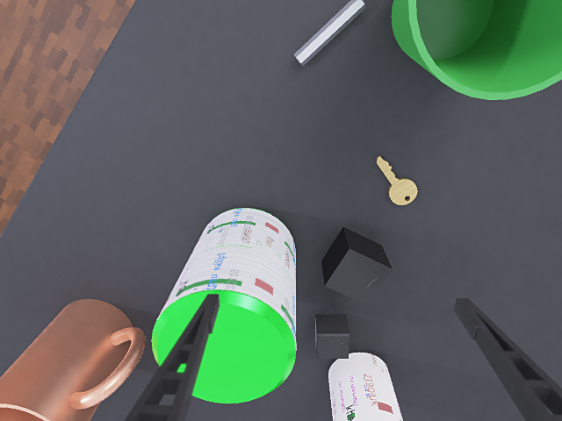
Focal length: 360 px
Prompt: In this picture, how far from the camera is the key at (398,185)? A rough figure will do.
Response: Approx. 25 centimeters.

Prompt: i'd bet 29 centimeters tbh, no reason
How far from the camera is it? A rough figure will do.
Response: Approx. 25 centimeters.

